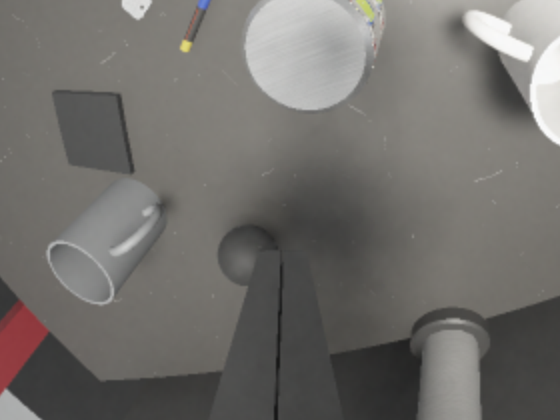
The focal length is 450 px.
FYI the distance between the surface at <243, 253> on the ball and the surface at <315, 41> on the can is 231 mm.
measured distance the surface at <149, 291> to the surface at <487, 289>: 413 mm
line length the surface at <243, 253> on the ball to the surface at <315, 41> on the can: 231 mm
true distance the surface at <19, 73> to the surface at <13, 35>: 45 mm
